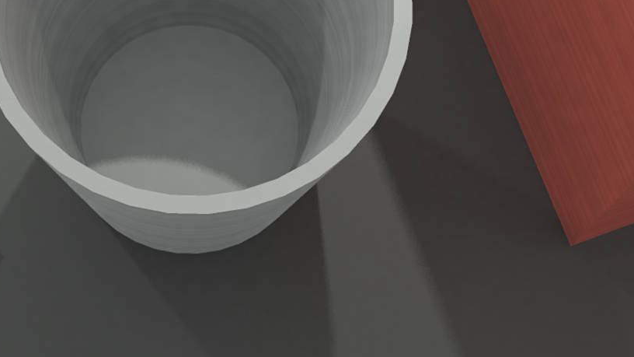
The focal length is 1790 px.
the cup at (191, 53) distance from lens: 37 centimetres.
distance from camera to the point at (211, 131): 36.7 centimetres.
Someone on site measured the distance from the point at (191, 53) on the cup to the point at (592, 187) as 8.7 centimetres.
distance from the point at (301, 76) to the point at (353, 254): 3.8 centimetres.
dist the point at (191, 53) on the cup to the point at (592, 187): 8.7 centimetres.
